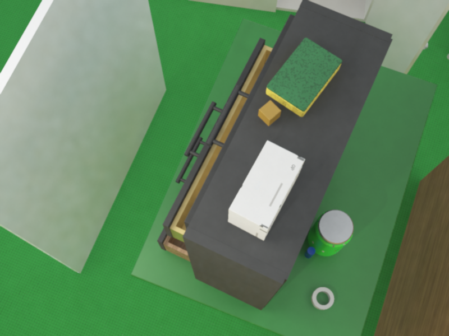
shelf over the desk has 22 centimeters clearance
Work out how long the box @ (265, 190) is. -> 13.8 centimeters
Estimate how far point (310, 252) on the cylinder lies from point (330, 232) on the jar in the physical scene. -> 10.2 centimeters
